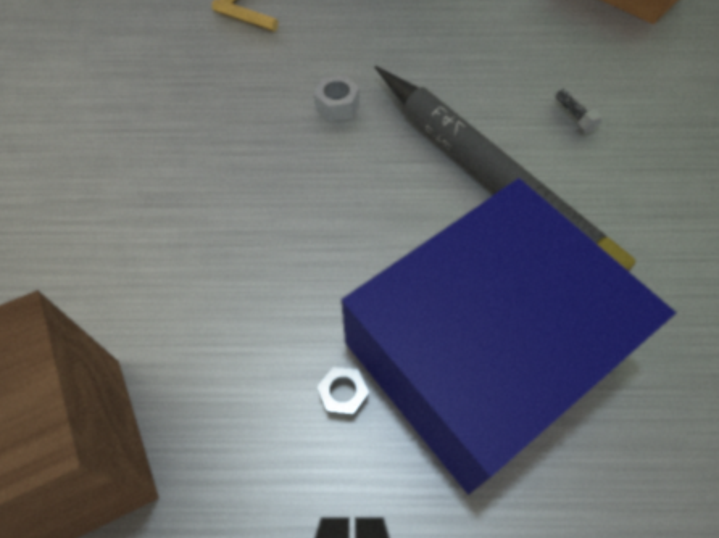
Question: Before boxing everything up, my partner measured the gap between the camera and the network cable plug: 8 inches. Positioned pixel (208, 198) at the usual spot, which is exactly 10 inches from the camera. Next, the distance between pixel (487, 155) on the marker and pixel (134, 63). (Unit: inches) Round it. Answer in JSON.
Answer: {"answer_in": 8}

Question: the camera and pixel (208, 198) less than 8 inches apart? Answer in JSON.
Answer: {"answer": false}

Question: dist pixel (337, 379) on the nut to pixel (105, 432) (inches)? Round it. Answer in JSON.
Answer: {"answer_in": 3}

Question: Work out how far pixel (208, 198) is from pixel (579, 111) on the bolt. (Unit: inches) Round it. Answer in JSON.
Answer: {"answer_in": 7}

